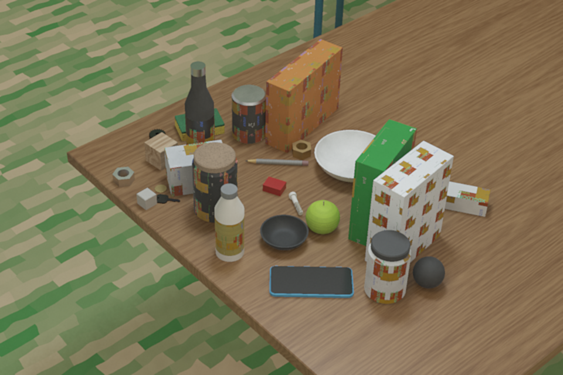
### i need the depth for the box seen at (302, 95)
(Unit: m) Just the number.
2.13

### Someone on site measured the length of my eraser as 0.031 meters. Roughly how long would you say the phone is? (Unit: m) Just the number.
0.15

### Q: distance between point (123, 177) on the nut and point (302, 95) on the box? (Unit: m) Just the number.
0.41

